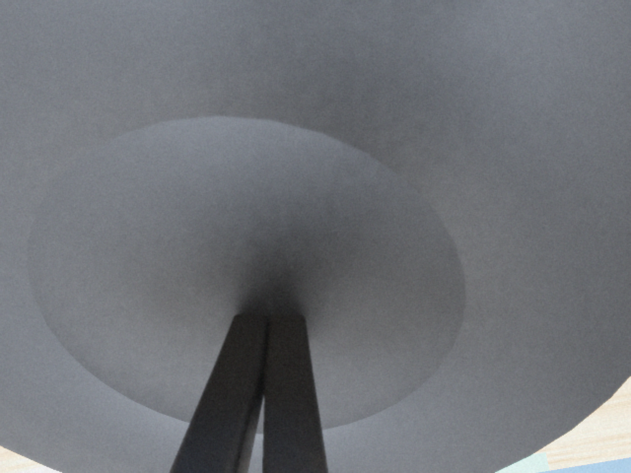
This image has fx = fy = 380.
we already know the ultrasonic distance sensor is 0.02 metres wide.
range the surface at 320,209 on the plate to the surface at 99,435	0.12 metres
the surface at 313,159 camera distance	0.08 metres
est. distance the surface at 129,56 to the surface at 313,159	0.04 metres
